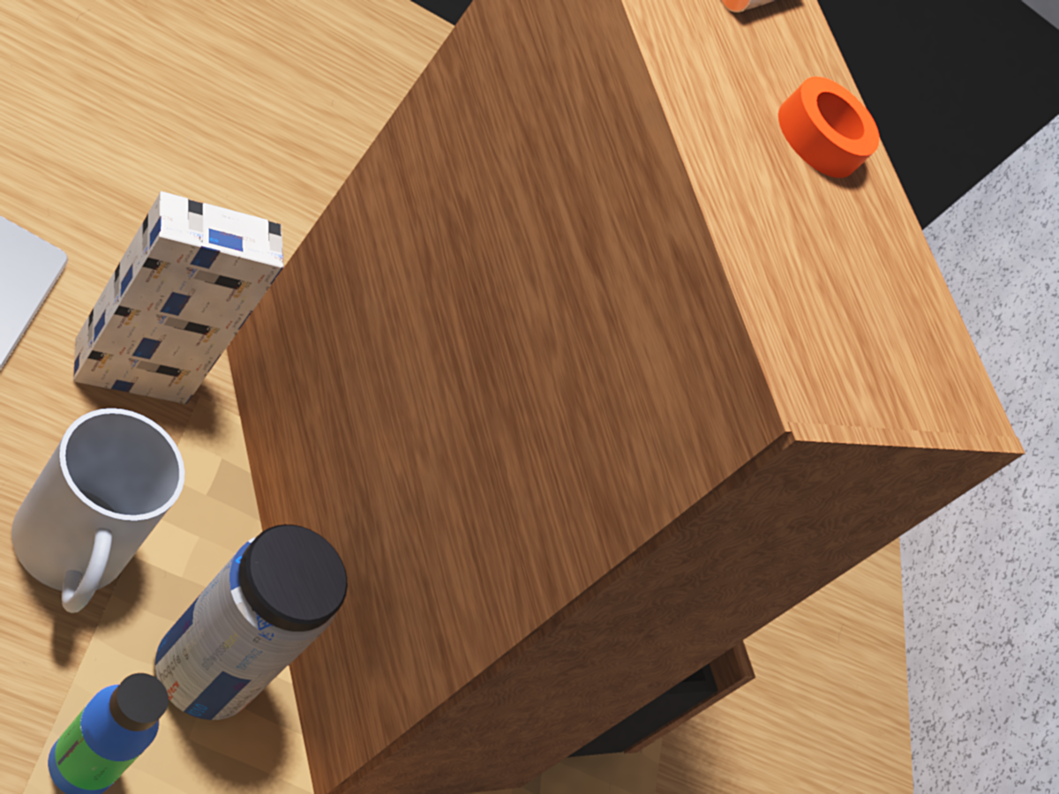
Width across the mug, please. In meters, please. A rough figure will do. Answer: 0.08 metres
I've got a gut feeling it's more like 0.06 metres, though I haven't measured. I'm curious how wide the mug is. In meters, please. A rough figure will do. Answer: 0.08 metres
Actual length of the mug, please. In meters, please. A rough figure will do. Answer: 0.13 metres
